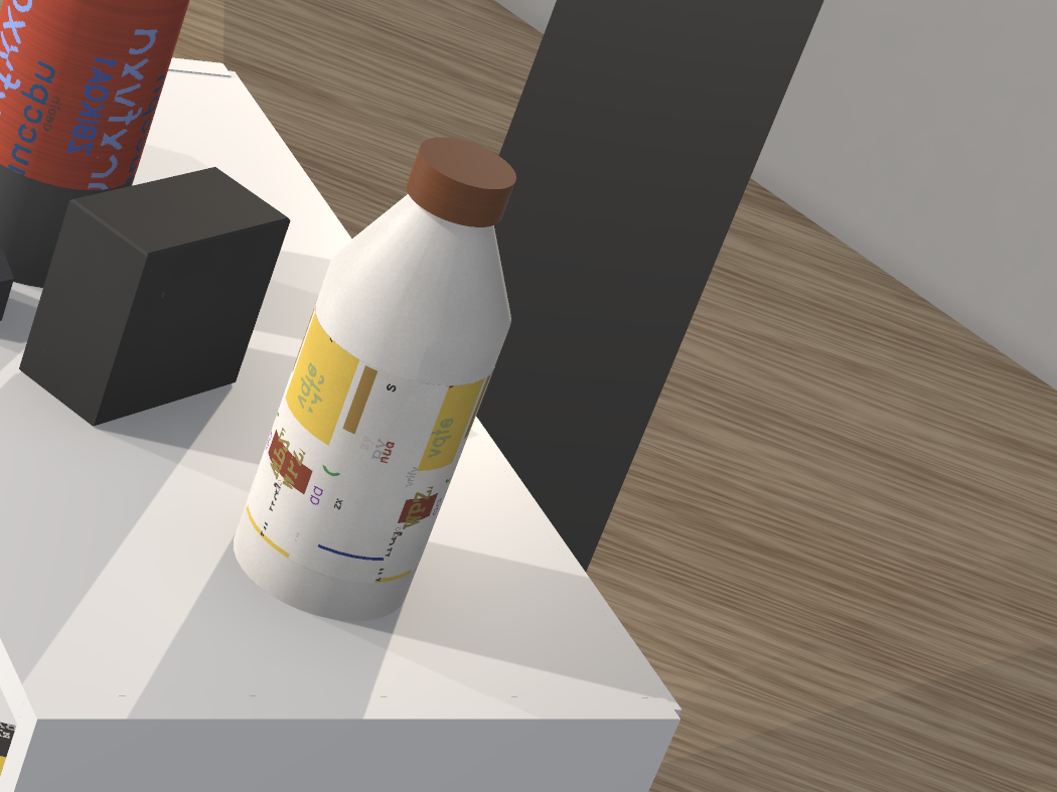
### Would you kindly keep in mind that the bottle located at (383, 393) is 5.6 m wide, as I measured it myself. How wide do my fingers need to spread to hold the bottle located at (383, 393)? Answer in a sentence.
About 5.6 cm, going by the photo. Is 5.6 m a typo?

